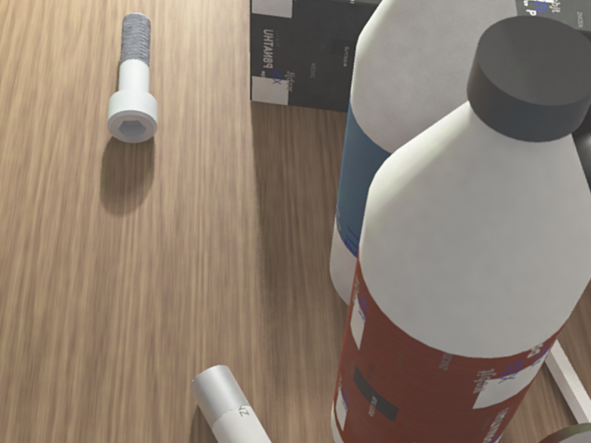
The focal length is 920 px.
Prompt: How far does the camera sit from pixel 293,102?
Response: roughly 48.8 cm

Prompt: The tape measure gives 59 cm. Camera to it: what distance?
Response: 59 cm

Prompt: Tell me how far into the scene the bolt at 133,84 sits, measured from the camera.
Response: roughly 56.6 cm

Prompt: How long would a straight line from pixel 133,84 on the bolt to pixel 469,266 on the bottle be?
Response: roughly 33 cm

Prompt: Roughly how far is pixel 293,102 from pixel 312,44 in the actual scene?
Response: roughly 5.3 cm

